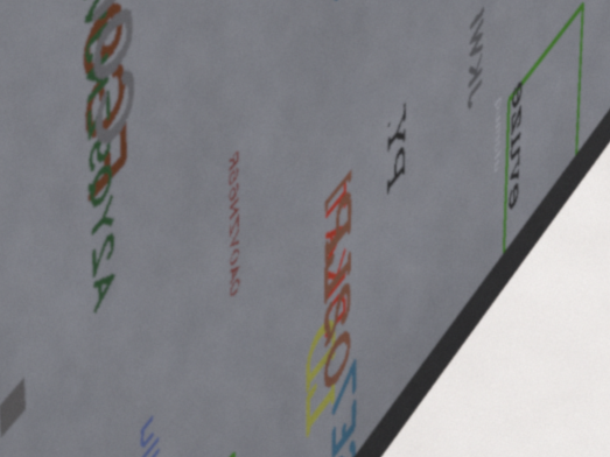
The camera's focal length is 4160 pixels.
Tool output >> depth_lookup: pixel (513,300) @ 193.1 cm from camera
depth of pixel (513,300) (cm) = 193.1
